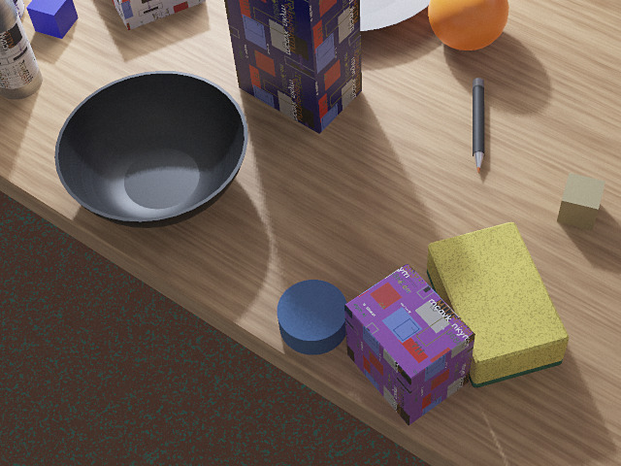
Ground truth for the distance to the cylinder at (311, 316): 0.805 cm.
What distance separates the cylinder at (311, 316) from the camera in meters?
Roughly 0.805 m. The 0.805 cm figure must have the wrong number or unit.
